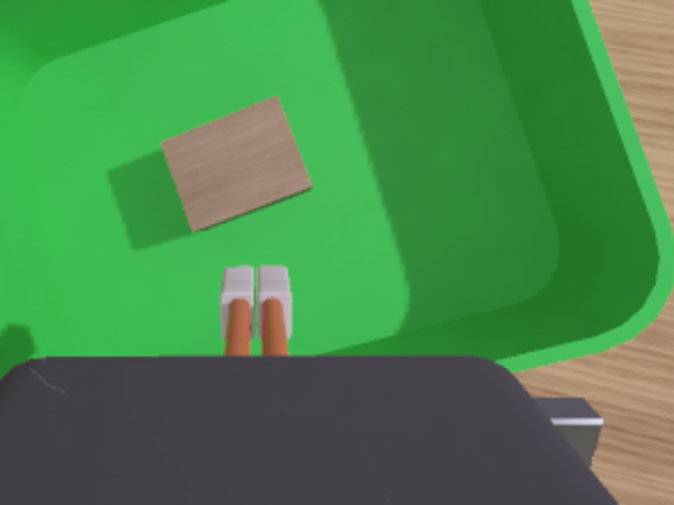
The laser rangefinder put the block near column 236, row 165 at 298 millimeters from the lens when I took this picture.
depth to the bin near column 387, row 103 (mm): 348
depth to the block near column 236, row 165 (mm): 298
